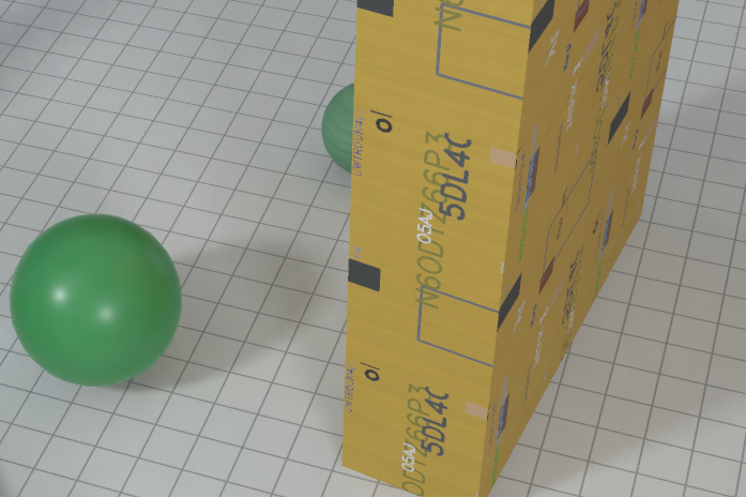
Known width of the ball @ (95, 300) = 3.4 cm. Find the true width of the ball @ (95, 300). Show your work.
True size ≈ 3.4 cm, as given
There's nothing to calculate: the width is 3.4 cm.
